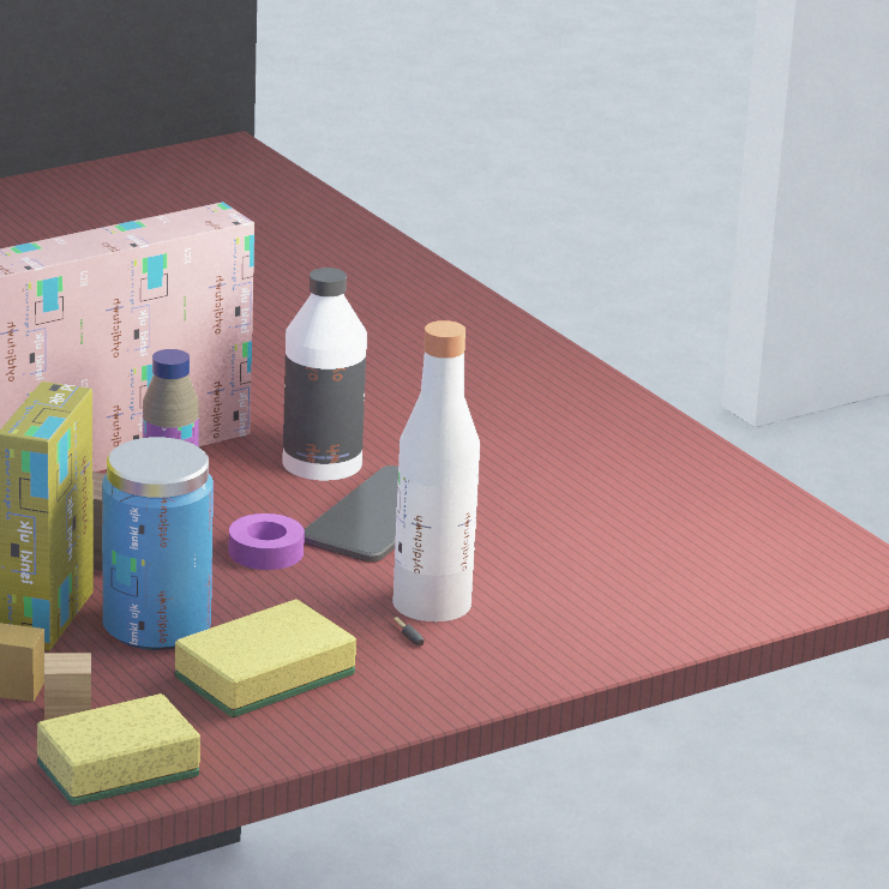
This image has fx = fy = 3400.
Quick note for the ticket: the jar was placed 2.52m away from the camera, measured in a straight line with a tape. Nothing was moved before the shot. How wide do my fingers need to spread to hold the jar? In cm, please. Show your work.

Depth ≈ 252.0 cm (given)
Edges: (102, 543), (211, 543)
Size in pixels = 211 − 102 = 109 px
Real size = depth × size in pixels / focal length = 252.0 × 109 / 3400 = 8.1 cm
